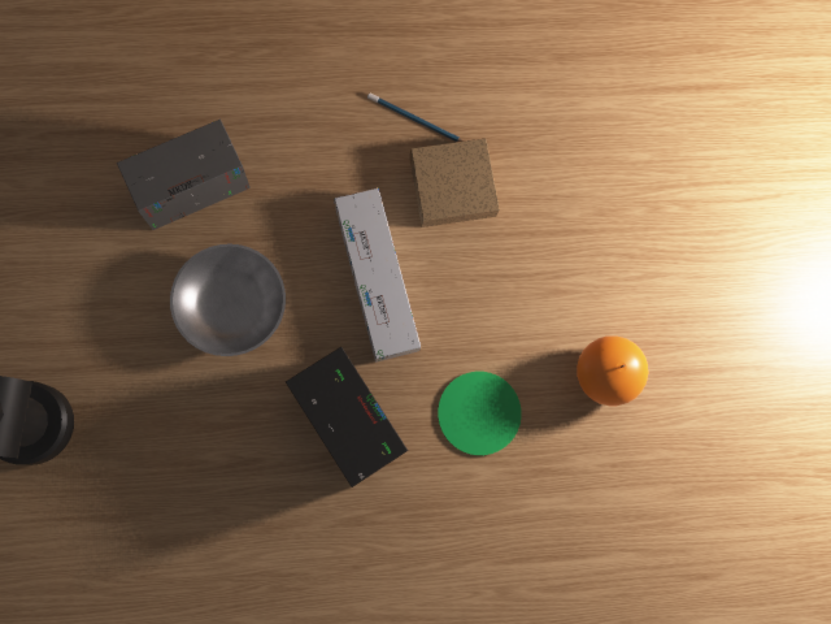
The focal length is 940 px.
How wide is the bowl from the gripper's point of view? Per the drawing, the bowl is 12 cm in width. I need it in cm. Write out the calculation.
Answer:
Actual size = 12.0 cm (as stated)
There's nothing to calculate: the width is 12.0 cm.
